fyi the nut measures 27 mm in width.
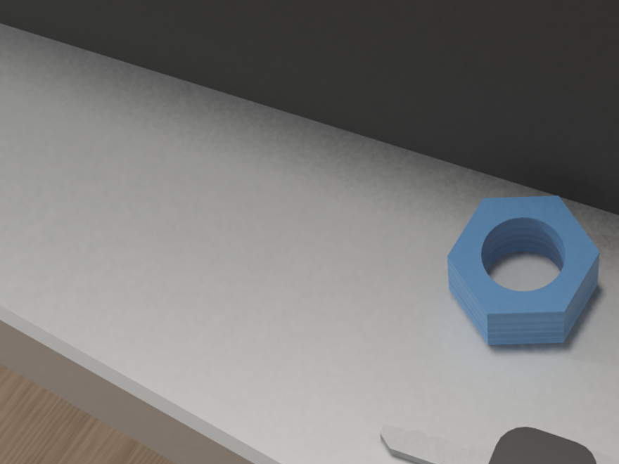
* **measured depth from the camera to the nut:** 435 mm
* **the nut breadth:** 27 mm
